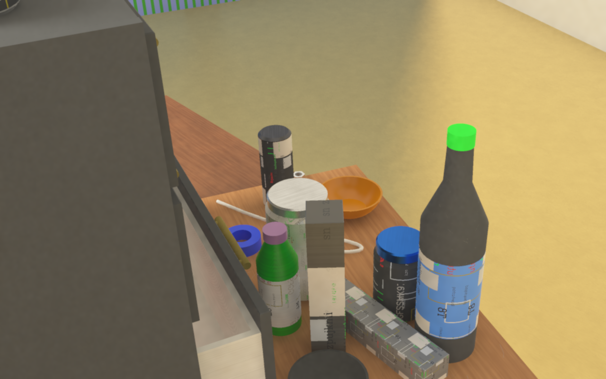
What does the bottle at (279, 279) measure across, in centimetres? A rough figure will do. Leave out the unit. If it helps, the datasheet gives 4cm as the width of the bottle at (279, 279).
4
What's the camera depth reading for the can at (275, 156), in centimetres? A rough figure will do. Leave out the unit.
87
